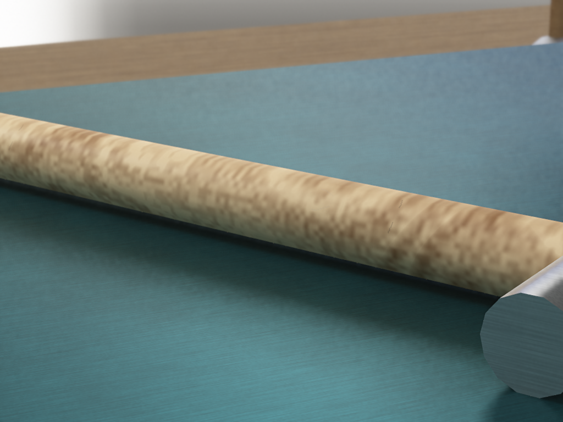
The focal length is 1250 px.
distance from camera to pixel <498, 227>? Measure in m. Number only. 0.356
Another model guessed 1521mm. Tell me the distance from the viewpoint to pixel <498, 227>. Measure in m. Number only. 0.356
